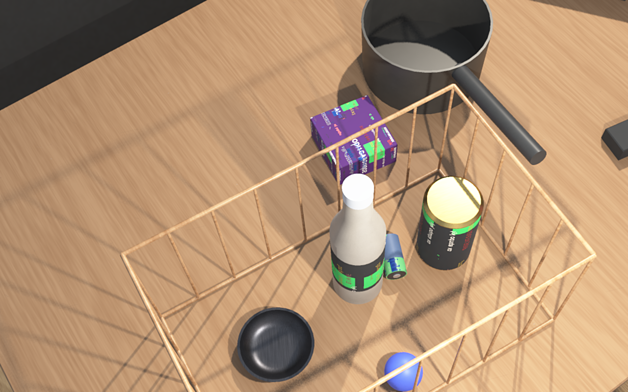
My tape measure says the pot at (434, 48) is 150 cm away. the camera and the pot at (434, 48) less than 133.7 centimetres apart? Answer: nope
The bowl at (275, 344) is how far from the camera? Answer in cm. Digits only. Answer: 123.3
